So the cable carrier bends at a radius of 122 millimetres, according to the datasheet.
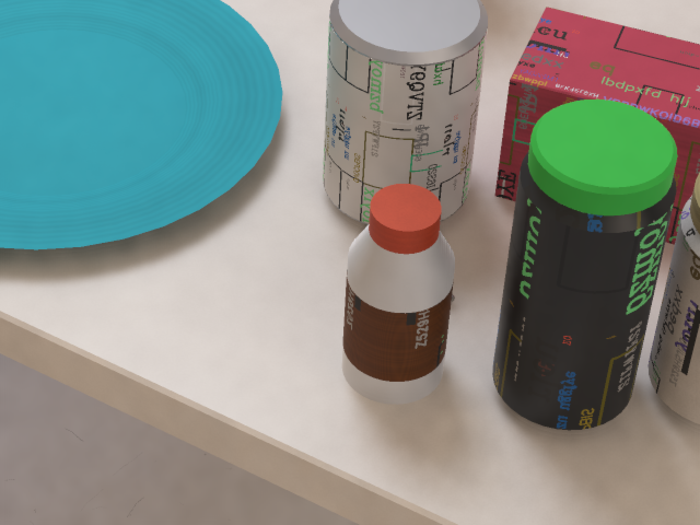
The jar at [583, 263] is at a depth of 739 millimetres.
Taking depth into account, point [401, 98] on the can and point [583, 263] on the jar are 147 millimetres apart.
